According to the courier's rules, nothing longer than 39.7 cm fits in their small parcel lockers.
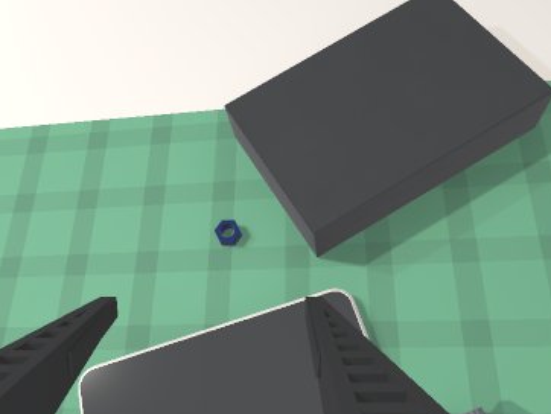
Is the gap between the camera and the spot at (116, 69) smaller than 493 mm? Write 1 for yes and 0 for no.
1

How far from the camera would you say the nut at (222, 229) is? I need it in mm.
approx. 279 mm

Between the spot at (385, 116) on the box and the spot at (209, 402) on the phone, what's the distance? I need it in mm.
approx. 168 mm

